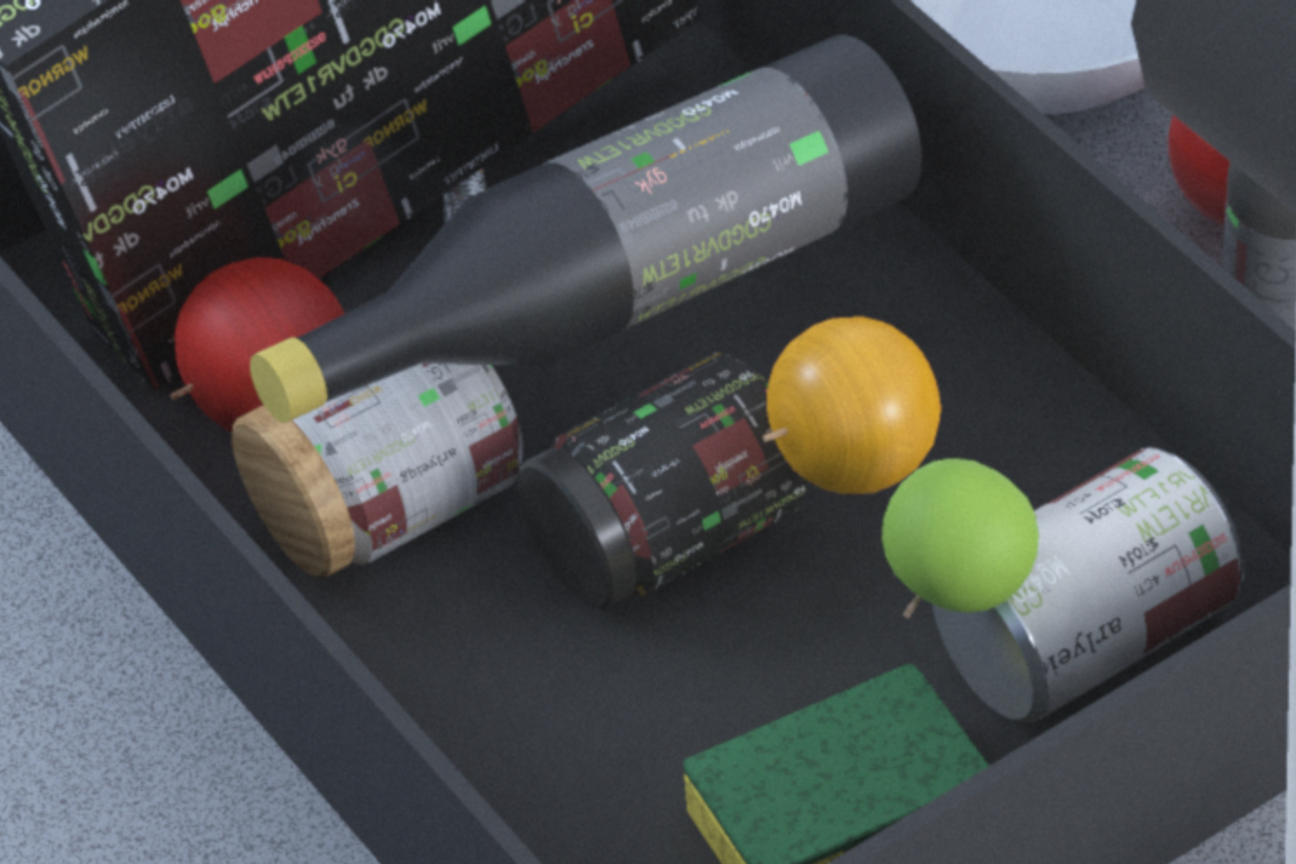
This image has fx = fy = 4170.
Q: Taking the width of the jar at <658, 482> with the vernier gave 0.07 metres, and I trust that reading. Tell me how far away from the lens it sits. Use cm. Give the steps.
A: True size = 7.0 cm (as stated)
Edges: (620, 404), (704, 560)
Size in pixels = √((704 - 620)² + (560 - 404)²) = 177 px
Distance = focal length × true size / size in pixels = 4170 × 7.0 / 177 = 164.9 cm
